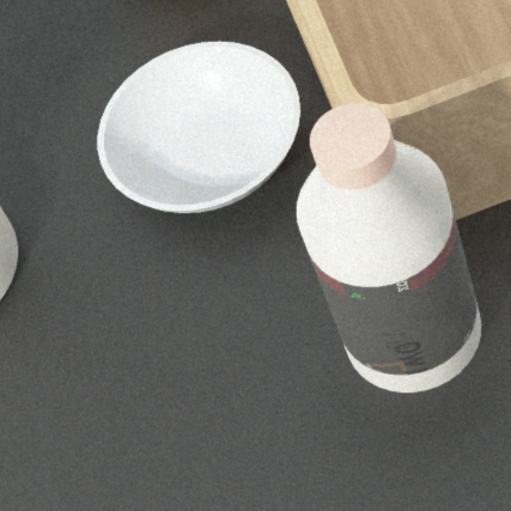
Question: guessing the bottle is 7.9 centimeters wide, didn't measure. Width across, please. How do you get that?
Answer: Depth ≈ 71.9 cm
Edges: (314, 267), (456, 227)
Span in the image = √((456 − 314)² + (267 − 227)²) = 148 px
Focal length ≈ 1860 px
Real span = depth × span in the image ÷ focal length = 71.9 × 148 ÷ 1860 = 5.7 cm
